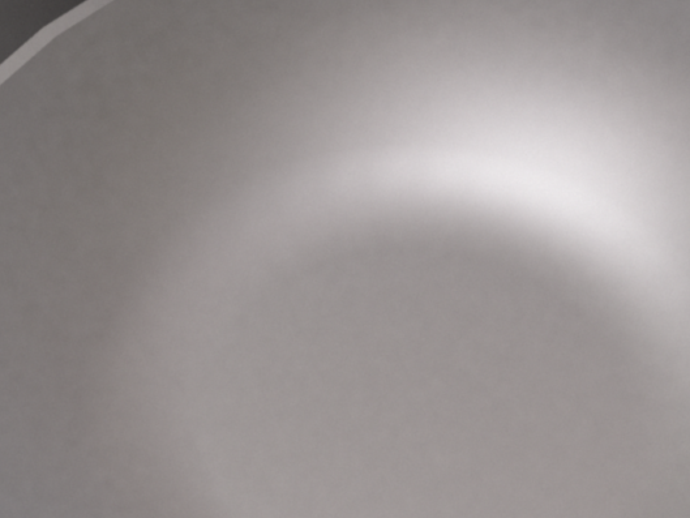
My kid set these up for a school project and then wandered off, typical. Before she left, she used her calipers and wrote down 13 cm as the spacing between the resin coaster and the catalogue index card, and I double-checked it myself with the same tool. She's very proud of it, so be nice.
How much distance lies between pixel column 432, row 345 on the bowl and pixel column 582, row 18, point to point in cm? Close to 6.3 cm.
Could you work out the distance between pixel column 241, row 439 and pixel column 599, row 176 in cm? approx 7.9 cm
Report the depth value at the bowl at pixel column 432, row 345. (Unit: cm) It's roughly 38.5 cm from the lens.
